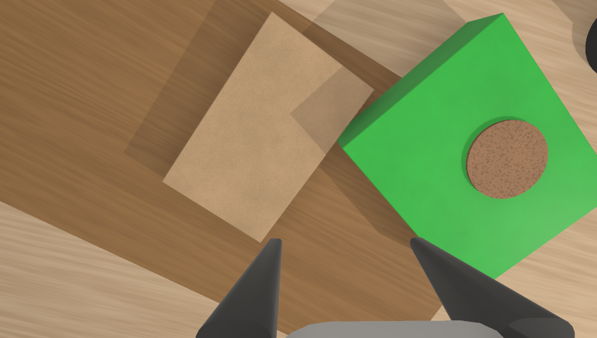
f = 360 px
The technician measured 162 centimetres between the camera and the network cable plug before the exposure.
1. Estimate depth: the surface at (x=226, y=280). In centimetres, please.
Approximately 50.3 cm.
